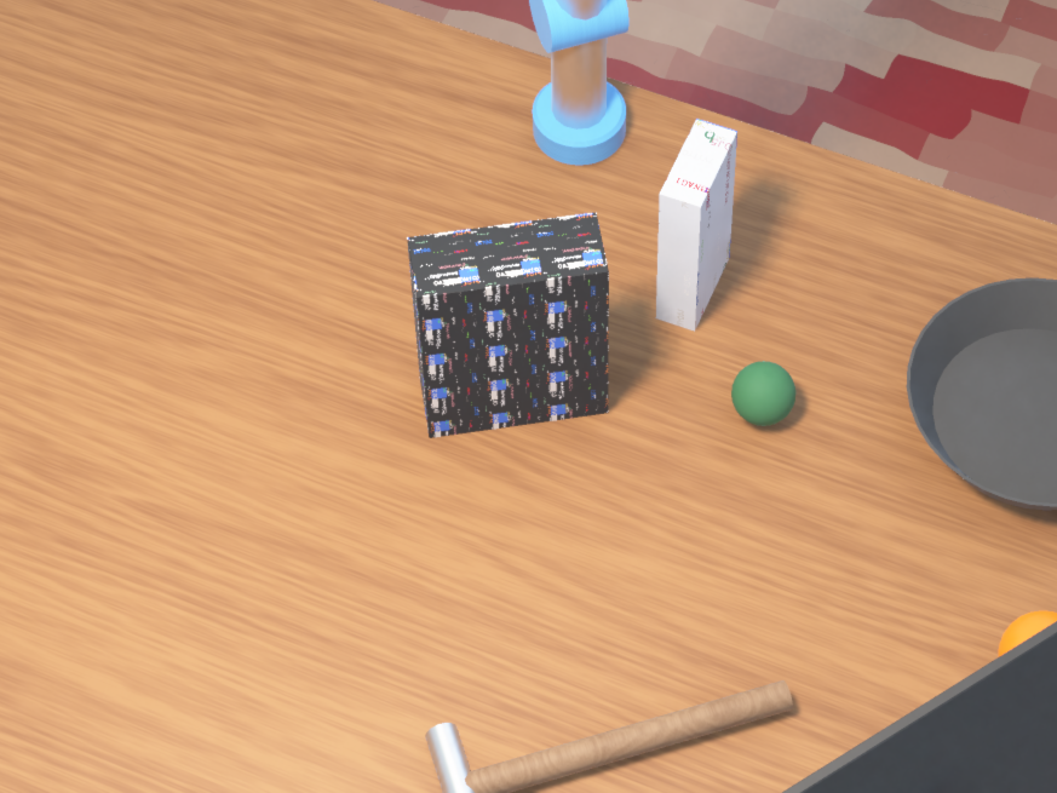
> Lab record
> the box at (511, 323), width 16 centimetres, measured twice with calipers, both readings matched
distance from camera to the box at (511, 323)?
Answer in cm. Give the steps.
Actual size = 16.0 cm (as stated)
Edge pixels: (417, 338), (607, 312)
Size in pixels = sqrt((607 - 417)**2 + (338 - 312)**2) = 192 px
Focal length ~ 2790 px
Distance from the camera = focal length * actual size / size in pixels = 2790 * 16.0 / 192 = 232.5 cm
